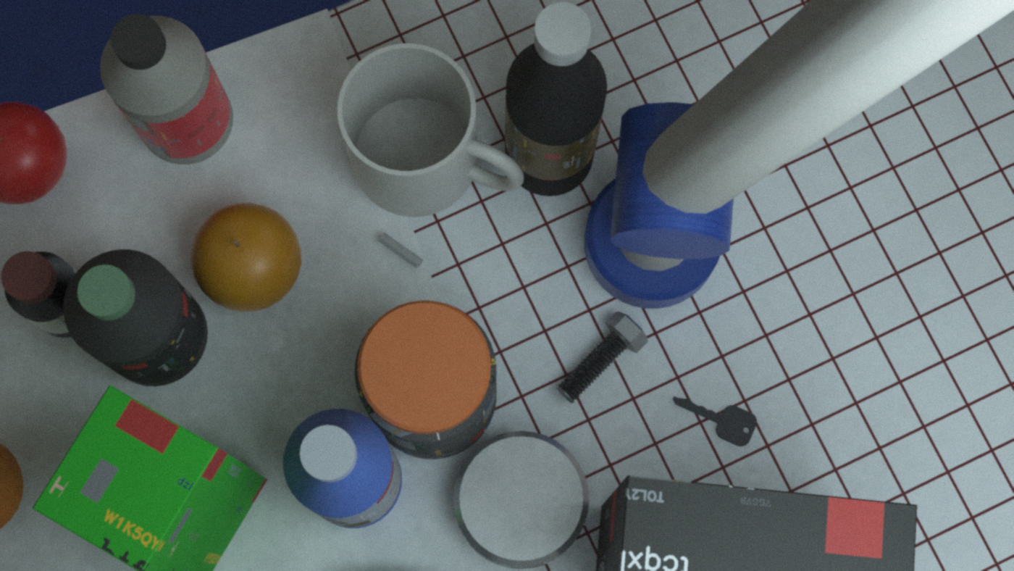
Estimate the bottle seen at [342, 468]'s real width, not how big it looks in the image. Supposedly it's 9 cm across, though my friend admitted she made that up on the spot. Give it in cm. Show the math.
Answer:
Depth ≈ 91.6 cm
Opposite edges: (316, 512), (372, 421)
Size in pixels = √((372 − 316)² + (512 − 421)²) = 107 px
Focal length ≈ 1600 px
Actual size = depth × size in pixels ÷ focal length = 91.6 × 107 ÷ 1600 = 6.1 cm
